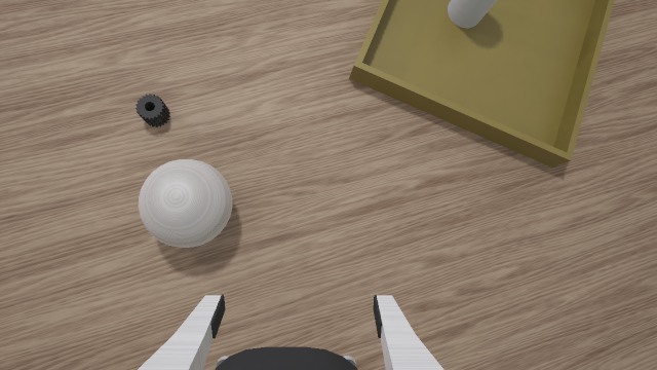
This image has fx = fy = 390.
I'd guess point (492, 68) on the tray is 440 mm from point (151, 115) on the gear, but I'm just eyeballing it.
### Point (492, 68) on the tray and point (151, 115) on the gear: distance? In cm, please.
31.7 centimeters

